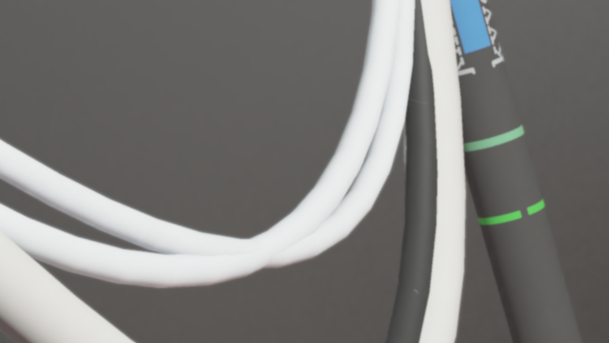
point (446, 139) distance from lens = 70.6 centimetres
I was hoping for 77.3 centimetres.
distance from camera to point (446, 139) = 70.6 centimetres
